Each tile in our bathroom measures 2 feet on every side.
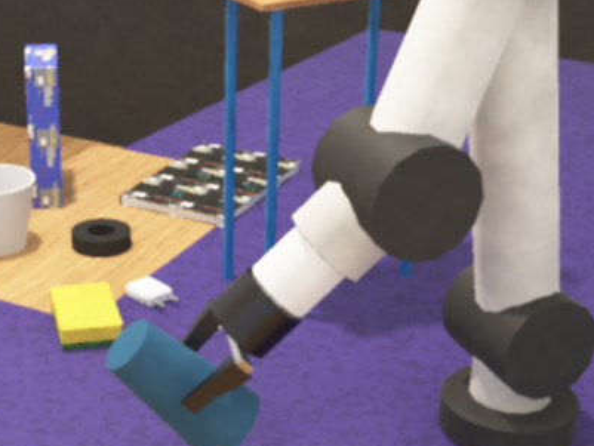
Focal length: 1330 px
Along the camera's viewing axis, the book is 5 feet out.
